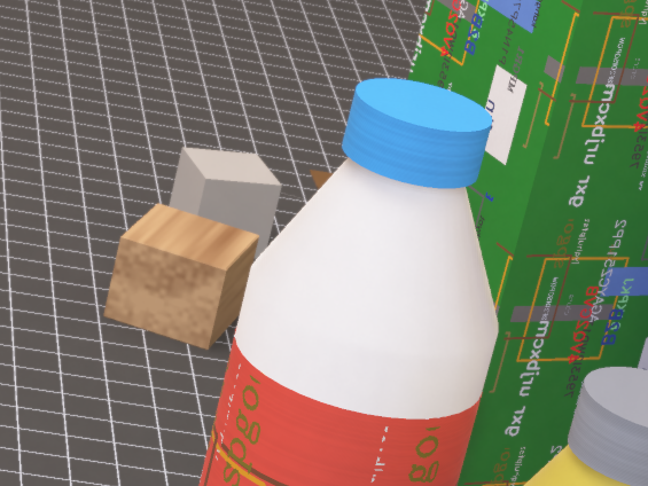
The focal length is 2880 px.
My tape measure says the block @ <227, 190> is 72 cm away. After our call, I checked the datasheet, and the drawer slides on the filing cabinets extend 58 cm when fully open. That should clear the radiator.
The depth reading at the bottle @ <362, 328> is 48 cm.
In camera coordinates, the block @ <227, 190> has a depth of 72 cm.
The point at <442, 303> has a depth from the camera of 48 cm.
